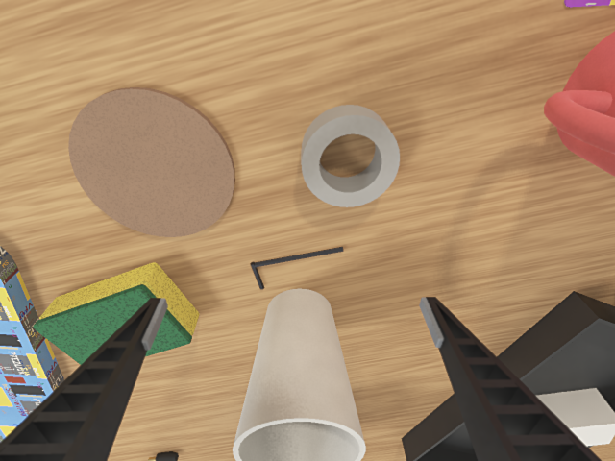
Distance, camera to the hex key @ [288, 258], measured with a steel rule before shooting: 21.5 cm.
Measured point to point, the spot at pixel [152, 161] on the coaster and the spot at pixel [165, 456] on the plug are 32.2 cm apart.
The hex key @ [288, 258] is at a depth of 21.5 cm.
